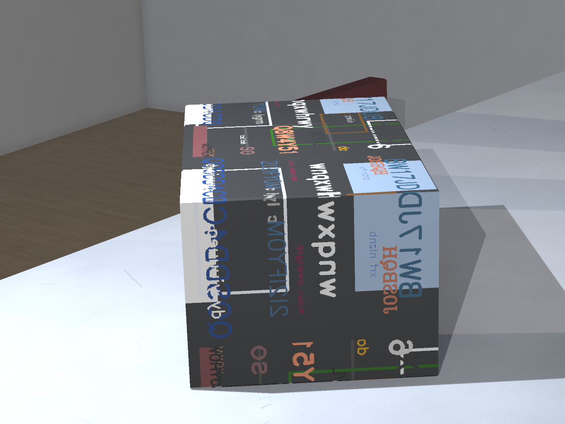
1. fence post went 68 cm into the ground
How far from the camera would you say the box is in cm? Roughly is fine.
roughly 49 cm
